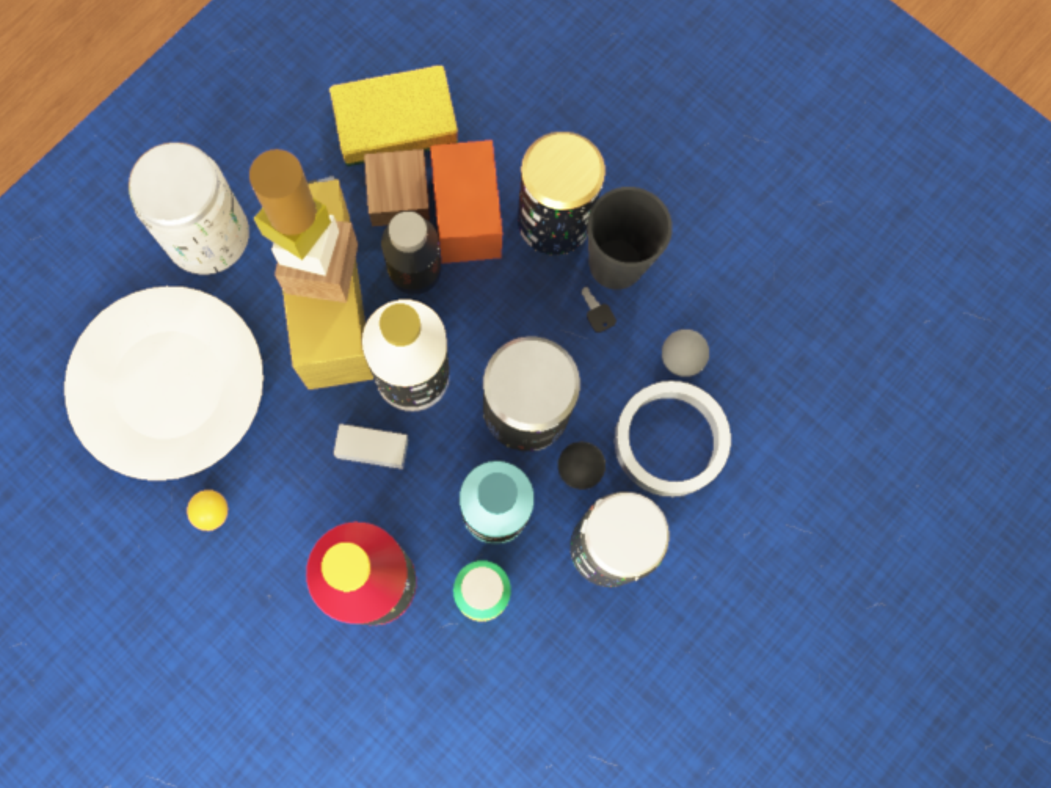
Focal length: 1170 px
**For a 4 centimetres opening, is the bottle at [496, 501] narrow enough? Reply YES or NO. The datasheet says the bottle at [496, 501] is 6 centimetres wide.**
NO

